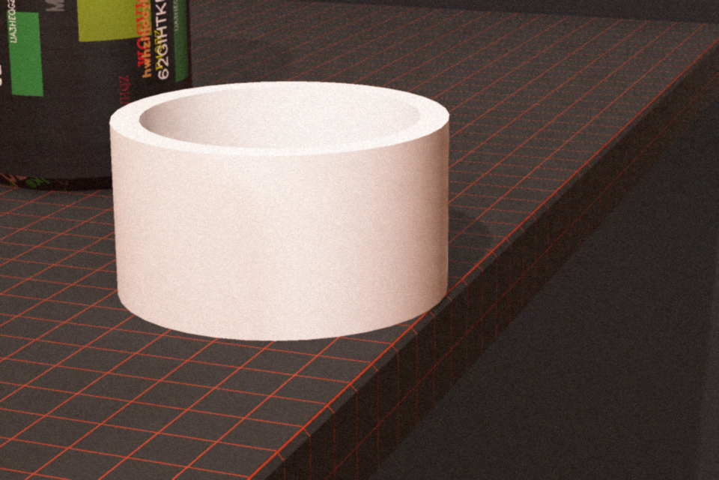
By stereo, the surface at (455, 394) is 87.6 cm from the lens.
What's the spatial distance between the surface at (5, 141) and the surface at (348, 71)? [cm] 20.4
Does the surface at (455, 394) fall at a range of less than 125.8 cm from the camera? Yes.
